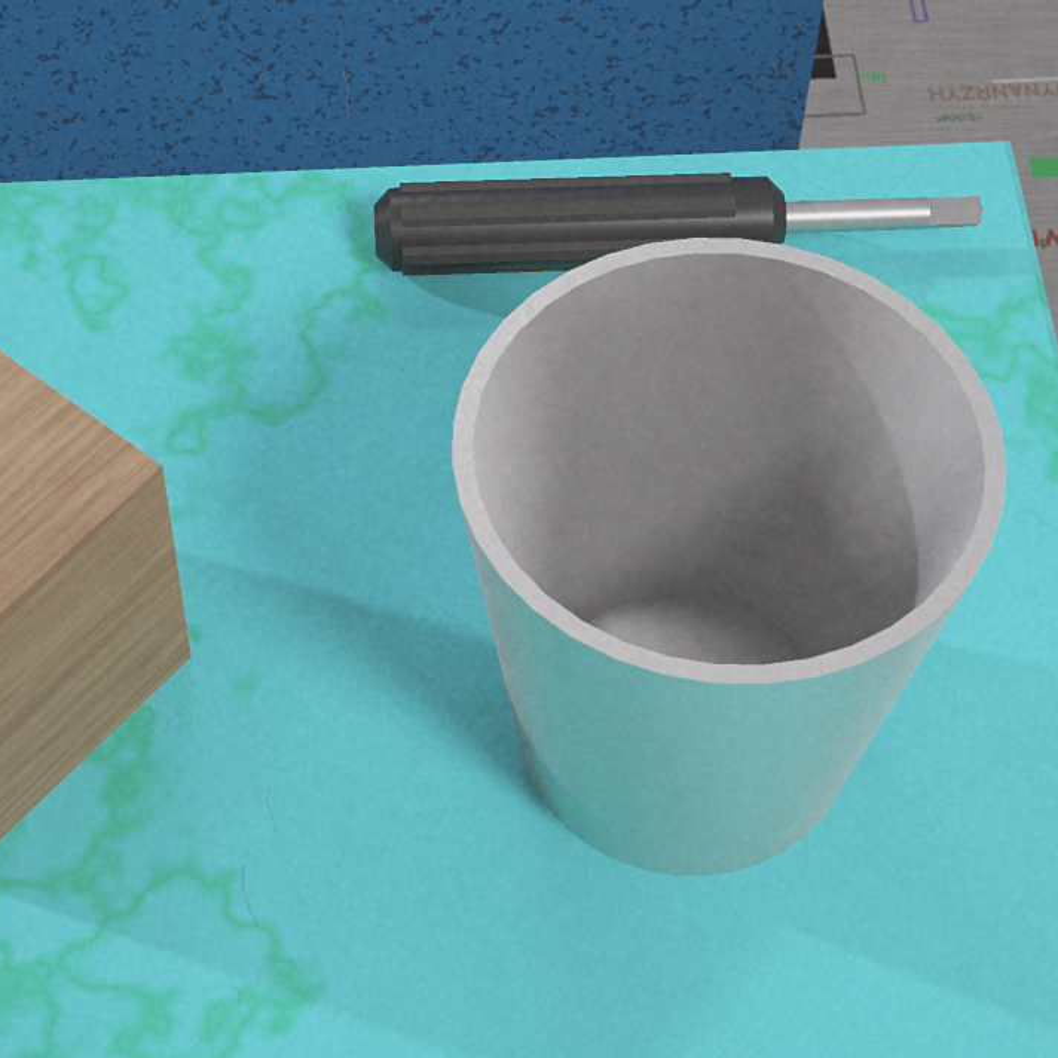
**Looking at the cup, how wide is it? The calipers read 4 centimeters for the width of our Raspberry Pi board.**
~8 centimeters.

